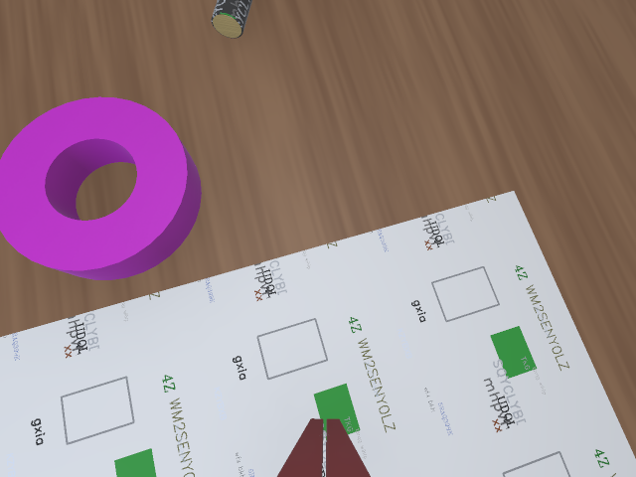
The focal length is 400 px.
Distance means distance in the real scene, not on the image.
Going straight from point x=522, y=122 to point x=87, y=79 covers 19.5 cm.
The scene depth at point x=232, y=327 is 15.1 cm.
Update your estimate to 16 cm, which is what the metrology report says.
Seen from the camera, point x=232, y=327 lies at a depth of 16 cm.
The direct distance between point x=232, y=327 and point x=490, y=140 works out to 14.4 cm.
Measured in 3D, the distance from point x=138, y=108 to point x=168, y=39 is 5.6 cm.
